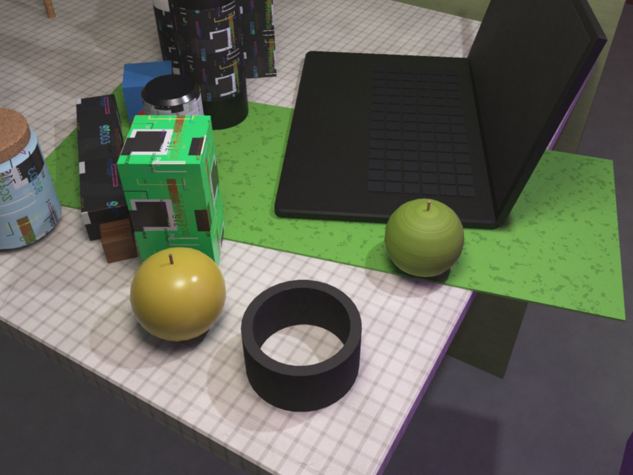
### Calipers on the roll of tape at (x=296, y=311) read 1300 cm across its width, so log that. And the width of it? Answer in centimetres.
About 8.8 cm, going by the photo. Is 1300 cm a typo?

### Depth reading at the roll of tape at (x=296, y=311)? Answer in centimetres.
~55.1 cm.

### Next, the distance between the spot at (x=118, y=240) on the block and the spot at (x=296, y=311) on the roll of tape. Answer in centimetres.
~18.4 cm.

